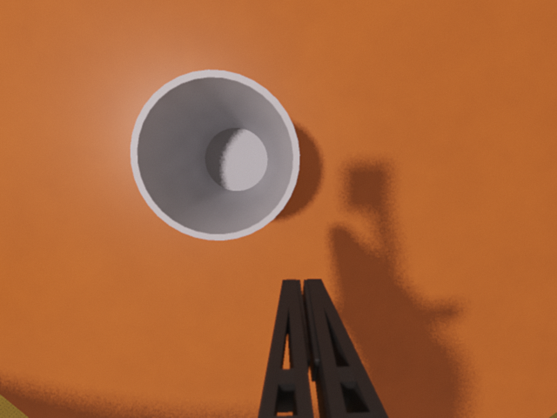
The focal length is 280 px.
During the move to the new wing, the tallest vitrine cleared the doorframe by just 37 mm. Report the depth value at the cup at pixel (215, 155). Approx. 222 mm.
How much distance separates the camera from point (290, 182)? Approx. 136 mm.
